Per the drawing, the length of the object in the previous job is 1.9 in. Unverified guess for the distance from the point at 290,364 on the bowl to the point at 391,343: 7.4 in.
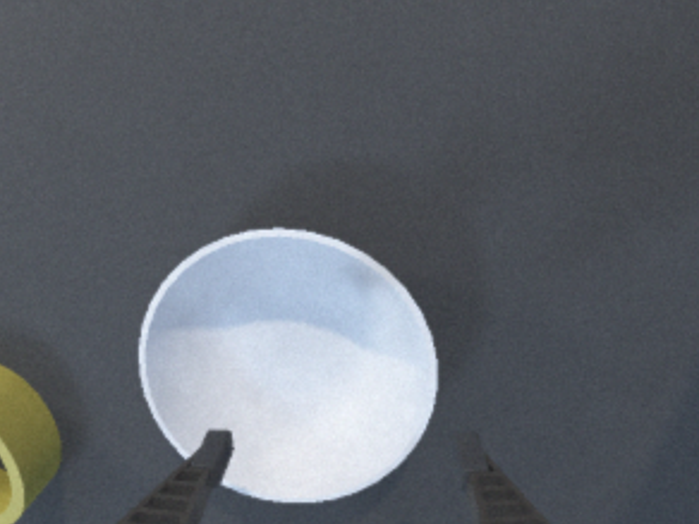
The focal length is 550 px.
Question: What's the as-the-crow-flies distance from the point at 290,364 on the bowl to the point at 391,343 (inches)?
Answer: Approximately 2.1 in.

